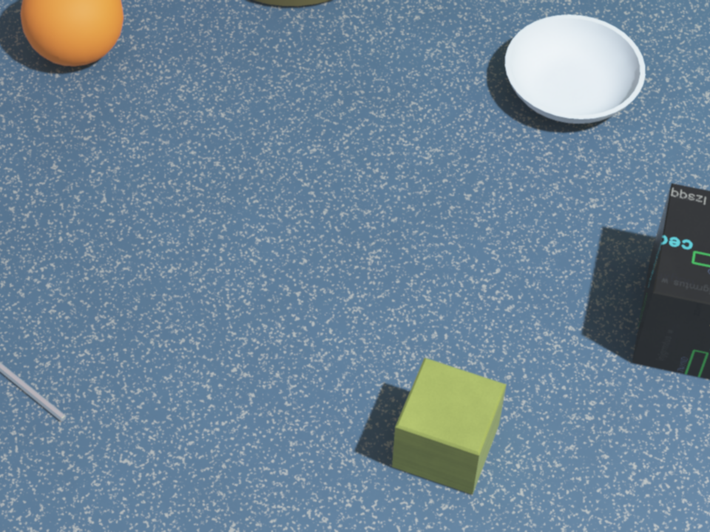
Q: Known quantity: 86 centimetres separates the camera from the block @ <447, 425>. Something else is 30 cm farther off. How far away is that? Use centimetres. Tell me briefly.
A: Going by the figure you gave, it's 116 cm.
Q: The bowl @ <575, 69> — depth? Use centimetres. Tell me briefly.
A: 106.5 cm.
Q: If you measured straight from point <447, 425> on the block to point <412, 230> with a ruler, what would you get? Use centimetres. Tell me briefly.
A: Straight line: 16.9 cm.
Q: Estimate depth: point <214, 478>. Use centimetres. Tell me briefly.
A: That's 89.2 cm.
